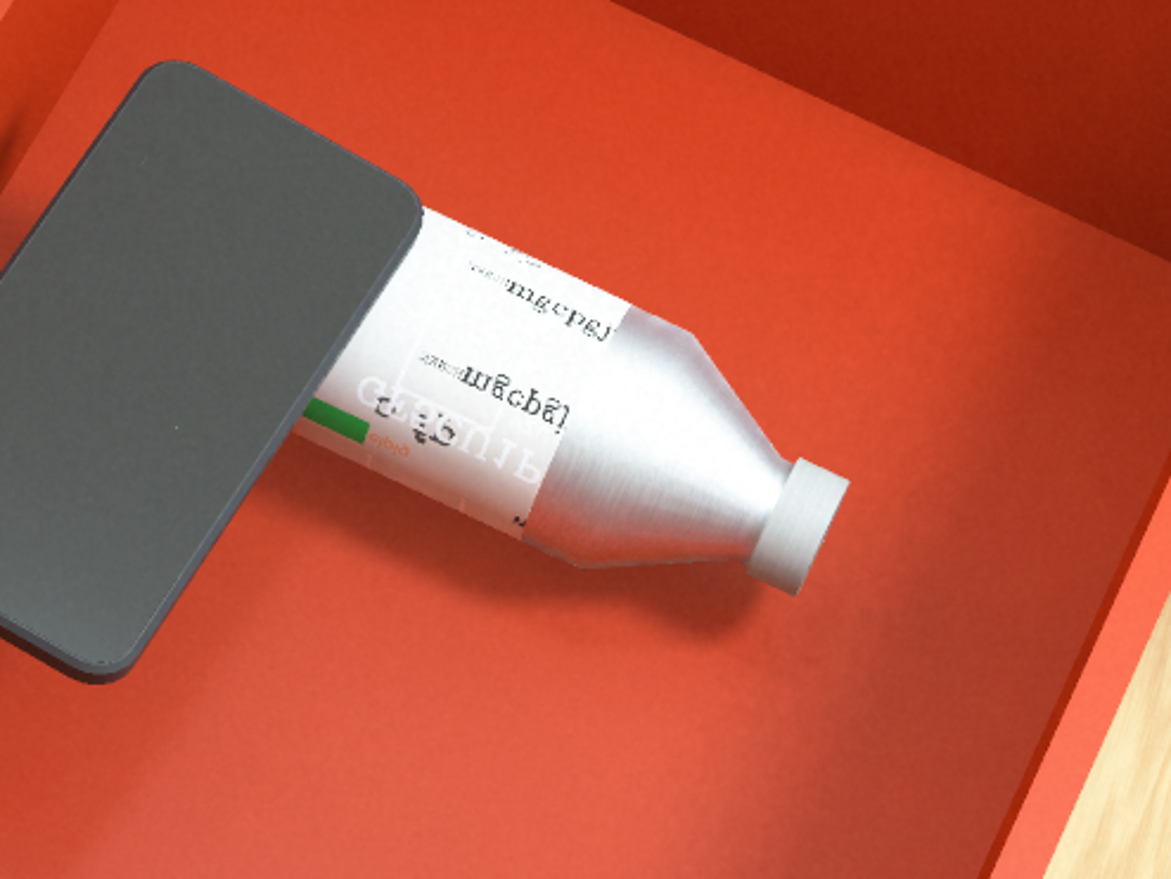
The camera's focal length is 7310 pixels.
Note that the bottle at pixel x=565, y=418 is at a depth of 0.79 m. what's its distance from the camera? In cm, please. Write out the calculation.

Depth = 79.0 cm (as stated)
There's nothing to calculate: the depth is 79.0 cm.
